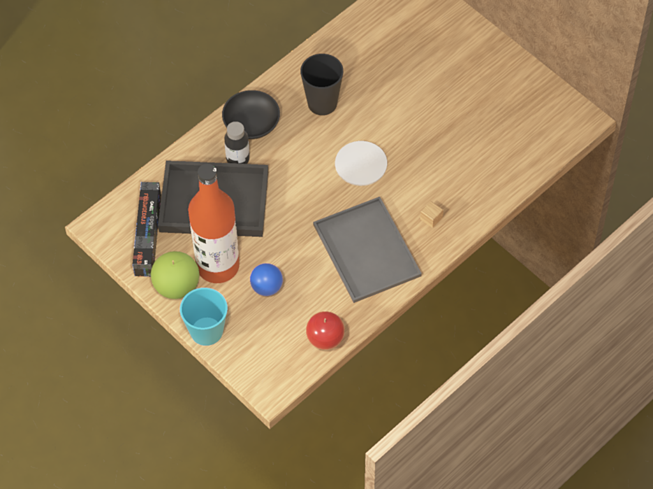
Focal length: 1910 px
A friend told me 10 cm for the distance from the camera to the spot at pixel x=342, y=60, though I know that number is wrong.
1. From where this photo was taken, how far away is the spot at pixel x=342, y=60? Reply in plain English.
Approximately 355 cm.
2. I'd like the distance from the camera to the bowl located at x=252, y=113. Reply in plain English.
Approximately 348 cm.
